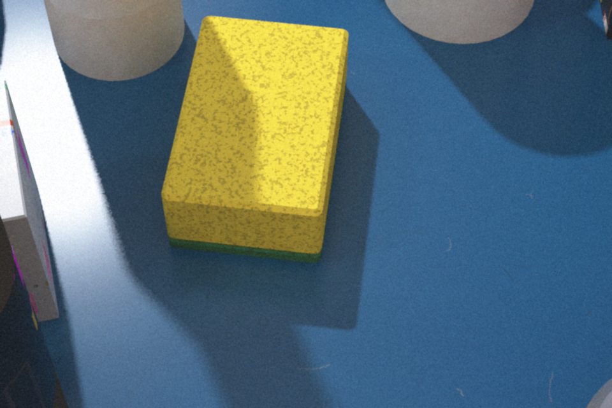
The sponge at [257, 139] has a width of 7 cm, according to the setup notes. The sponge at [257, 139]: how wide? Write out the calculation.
Actual size ≈ 7.0 cm (from the question)
No estimate is needed, so the answer is 7.0 cm.
